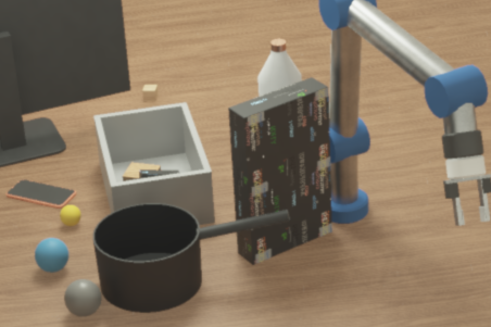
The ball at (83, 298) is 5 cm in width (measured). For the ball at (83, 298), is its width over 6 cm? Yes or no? No.
